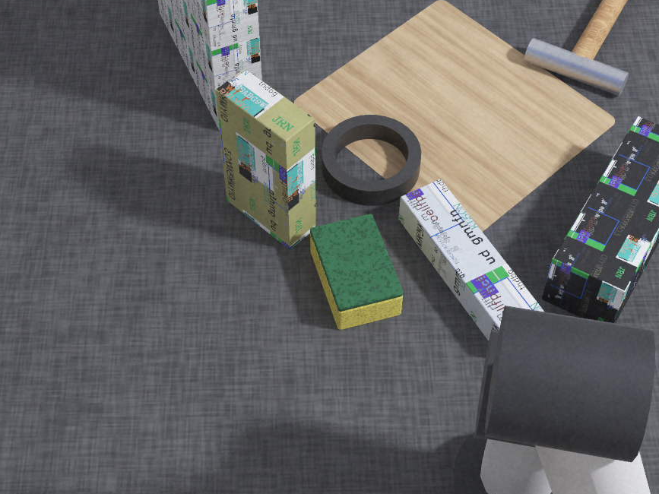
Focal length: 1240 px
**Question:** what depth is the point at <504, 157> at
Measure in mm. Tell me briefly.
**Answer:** About 1302 mm.

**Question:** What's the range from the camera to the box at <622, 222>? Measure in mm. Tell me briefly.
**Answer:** Around 1168 mm.

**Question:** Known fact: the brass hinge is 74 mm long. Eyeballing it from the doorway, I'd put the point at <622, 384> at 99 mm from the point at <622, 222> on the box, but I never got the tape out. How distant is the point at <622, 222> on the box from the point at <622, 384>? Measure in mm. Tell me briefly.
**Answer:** Close to 470 mm.

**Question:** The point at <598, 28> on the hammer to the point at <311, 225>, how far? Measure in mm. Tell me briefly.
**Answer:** Roughly 409 mm in a straight line.

